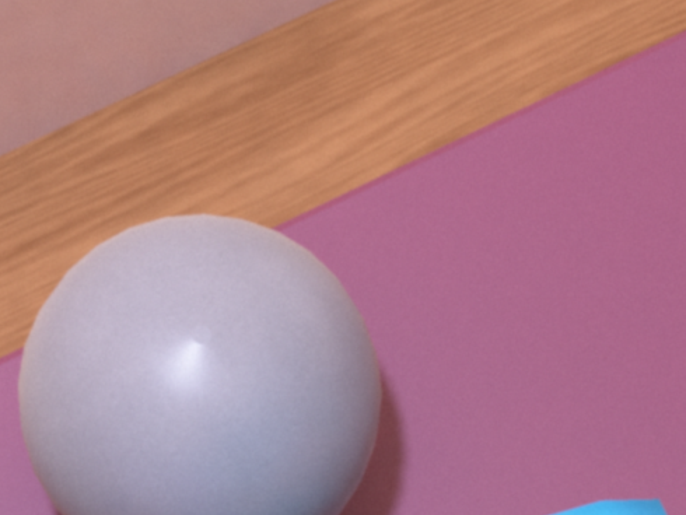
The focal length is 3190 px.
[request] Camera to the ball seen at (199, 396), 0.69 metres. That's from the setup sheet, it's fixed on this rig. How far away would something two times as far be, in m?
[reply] 1.38 metres
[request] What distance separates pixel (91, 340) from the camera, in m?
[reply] Around 0.699 metres
